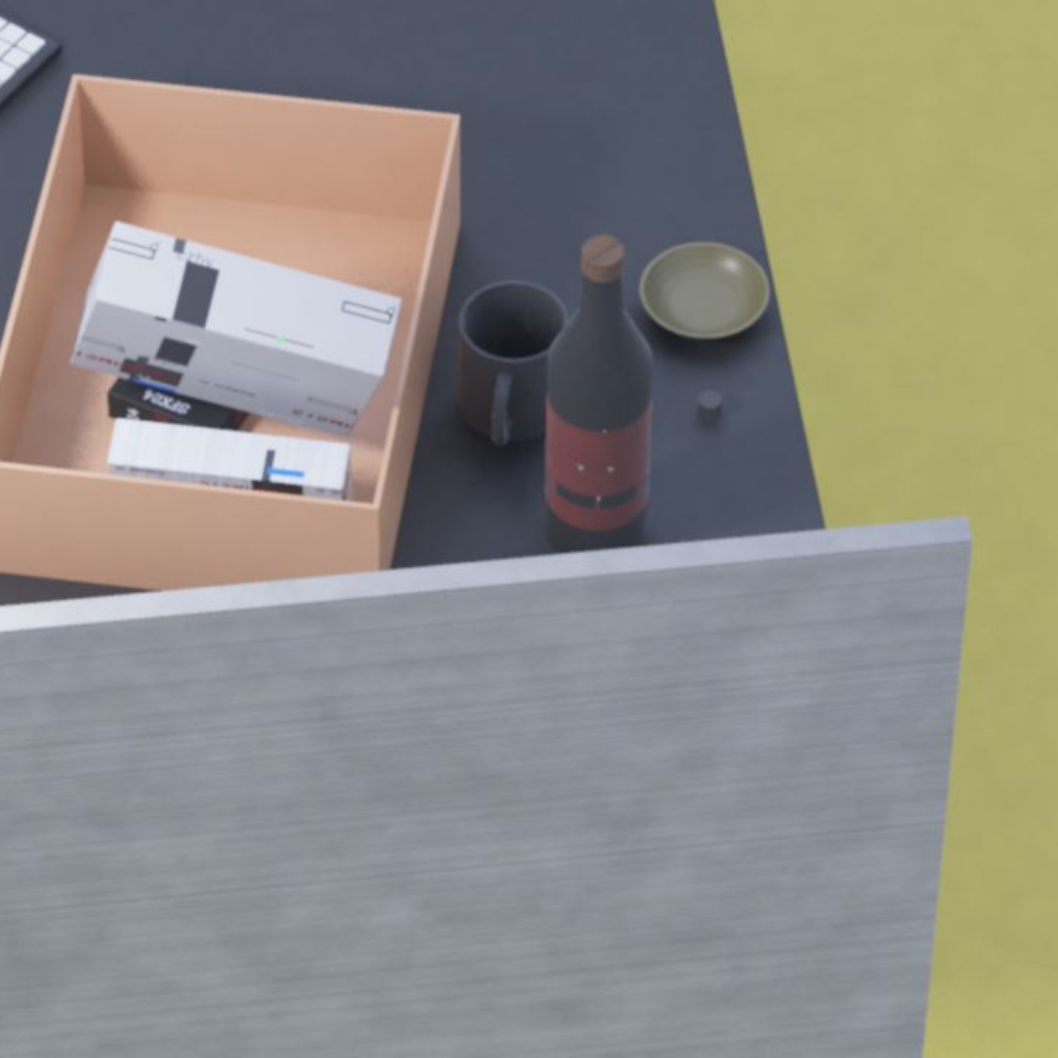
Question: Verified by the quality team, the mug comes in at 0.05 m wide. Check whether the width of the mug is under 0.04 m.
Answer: no

